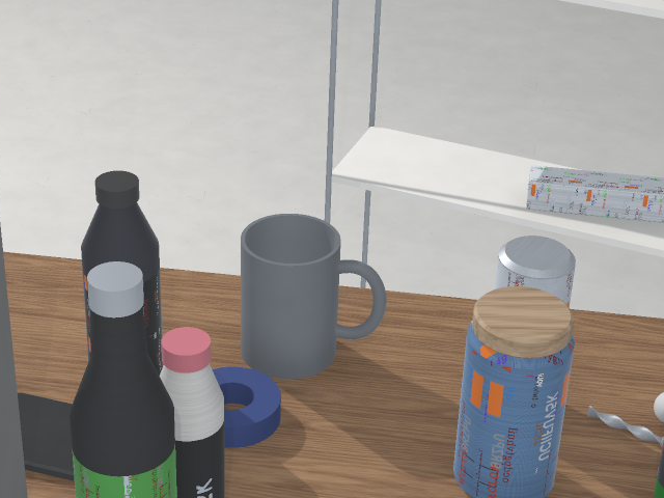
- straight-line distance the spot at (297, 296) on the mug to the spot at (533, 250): 17.5 cm
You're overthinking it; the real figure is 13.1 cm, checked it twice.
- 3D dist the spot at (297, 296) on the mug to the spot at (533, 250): 13.1 cm
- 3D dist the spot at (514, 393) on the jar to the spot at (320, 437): 13 cm
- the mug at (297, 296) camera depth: 80.1 cm
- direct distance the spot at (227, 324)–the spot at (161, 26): 158.6 cm
